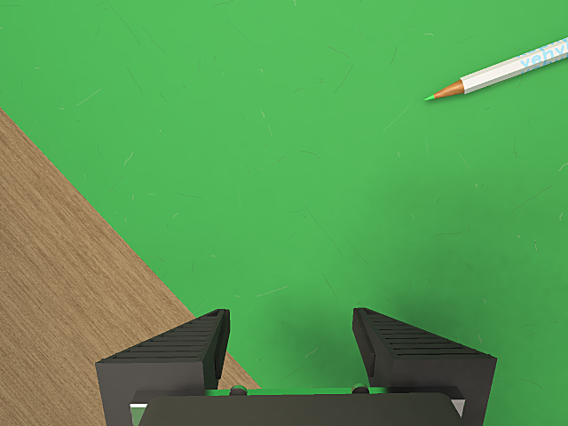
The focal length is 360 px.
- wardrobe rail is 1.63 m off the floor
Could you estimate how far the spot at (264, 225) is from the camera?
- 0.259 m
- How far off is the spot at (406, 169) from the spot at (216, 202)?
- 0.136 m
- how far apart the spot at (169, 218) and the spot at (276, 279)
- 0.097 m
